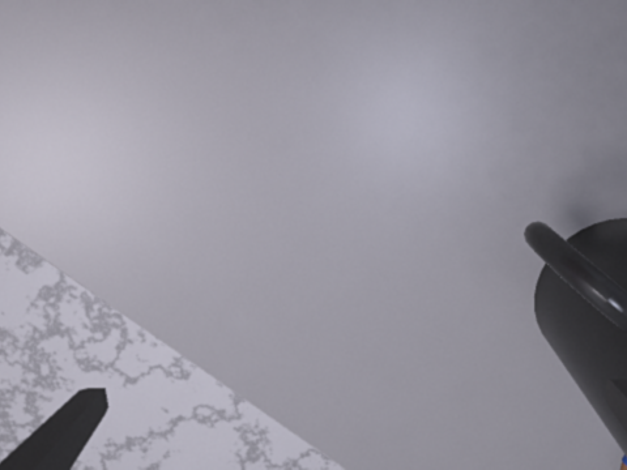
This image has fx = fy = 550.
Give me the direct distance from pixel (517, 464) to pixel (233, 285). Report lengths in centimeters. Looks like 17.2 cm.
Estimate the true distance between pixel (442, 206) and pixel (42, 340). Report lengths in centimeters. Approximately 113.7 cm.
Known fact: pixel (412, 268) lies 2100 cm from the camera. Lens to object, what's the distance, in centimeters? About 25.1 cm, going by the photo. Is 2100 cm a typo?
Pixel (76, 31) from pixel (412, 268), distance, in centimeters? That's roughly 17.3 cm.
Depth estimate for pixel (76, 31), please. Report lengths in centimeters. Approximately 23.3 cm.
